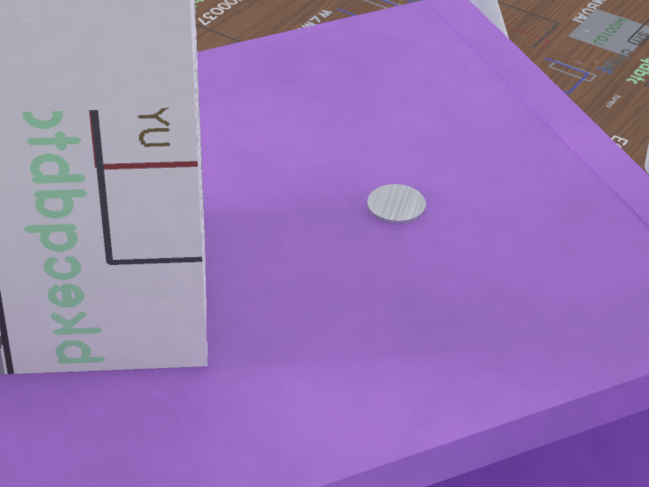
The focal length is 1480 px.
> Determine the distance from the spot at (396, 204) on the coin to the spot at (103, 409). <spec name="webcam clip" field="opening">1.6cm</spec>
~12.4cm
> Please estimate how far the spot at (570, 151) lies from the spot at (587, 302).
~7.7cm
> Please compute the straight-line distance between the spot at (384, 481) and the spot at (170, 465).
~5.8cm
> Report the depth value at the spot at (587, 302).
~44.8cm
